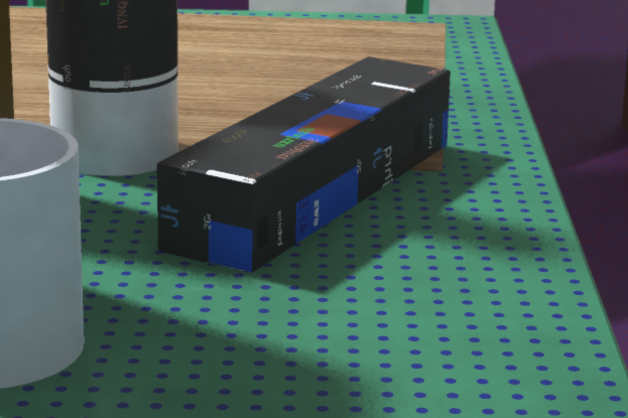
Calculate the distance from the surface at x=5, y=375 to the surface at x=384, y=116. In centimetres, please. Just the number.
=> 24.4
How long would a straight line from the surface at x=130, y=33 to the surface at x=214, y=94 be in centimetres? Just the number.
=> 14.7
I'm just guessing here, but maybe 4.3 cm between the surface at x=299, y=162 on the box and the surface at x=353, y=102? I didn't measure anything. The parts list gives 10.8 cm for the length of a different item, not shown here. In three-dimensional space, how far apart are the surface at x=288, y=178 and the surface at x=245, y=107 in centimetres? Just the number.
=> 19.9
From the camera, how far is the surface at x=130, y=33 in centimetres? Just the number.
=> 75.8
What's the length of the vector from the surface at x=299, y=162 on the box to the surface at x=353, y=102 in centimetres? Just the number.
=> 7.7
